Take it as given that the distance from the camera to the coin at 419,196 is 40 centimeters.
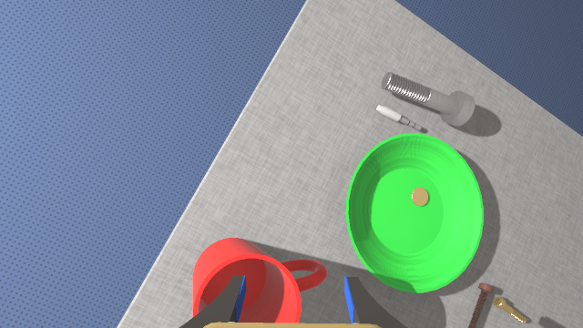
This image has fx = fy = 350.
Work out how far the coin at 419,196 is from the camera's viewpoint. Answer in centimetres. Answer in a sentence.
That's 40 centimeters.
